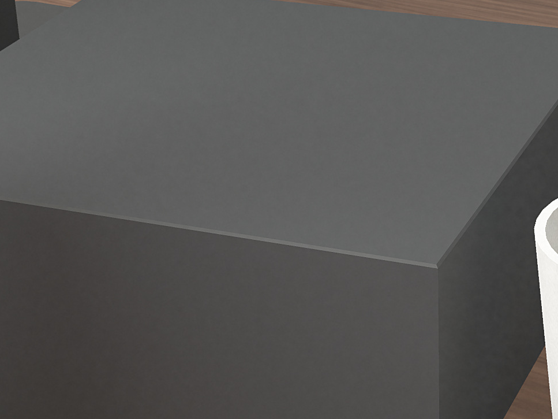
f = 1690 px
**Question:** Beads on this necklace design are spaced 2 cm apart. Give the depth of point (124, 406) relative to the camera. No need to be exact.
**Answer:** roughly 55 cm

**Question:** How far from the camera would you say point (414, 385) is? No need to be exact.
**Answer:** roughly 50 cm

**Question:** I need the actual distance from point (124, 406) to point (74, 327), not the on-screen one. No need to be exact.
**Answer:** roughly 3 cm

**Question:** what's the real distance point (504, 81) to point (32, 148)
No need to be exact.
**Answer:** roughly 17 cm

